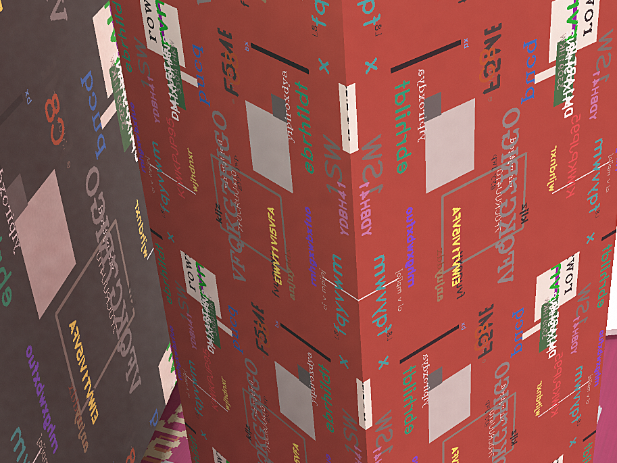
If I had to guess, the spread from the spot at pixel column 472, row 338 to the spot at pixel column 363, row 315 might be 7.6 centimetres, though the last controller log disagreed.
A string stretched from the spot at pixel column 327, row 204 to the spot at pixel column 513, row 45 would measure 4 centimetres.
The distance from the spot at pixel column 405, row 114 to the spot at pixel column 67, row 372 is 14 centimetres.
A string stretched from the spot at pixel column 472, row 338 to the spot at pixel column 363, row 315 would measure 3.2 centimetres.
